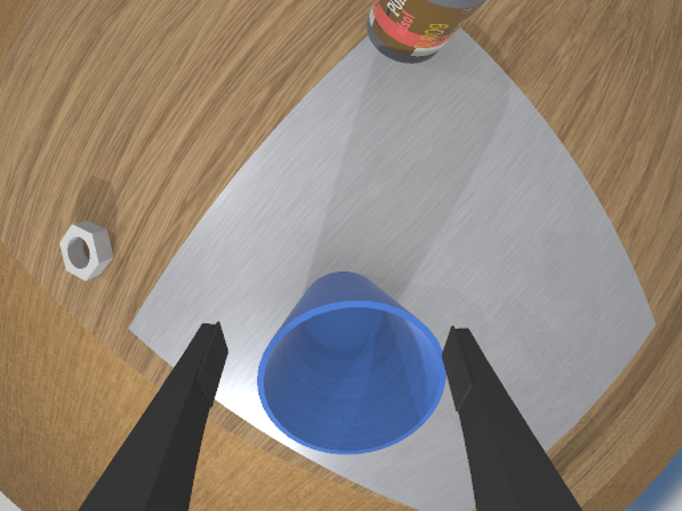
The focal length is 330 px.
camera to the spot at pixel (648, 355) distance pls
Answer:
~0.271 meters.
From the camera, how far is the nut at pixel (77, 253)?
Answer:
~0.207 meters.
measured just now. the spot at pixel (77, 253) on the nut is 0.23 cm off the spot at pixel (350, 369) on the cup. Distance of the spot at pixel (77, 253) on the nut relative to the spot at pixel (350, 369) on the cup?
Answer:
0.23 cm can't be right. It looks like about 0.23 meters.
